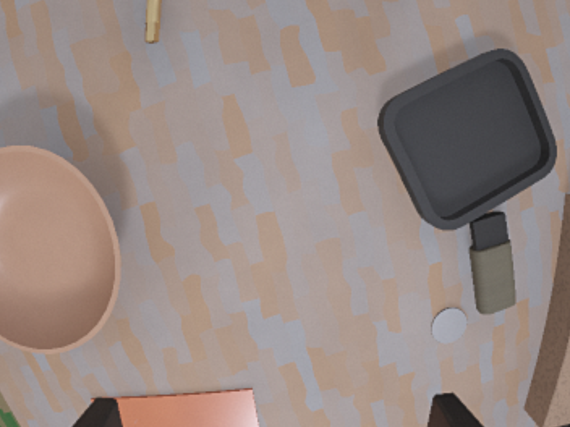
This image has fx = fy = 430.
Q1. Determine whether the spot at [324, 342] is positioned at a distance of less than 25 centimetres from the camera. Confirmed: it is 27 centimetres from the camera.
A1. no

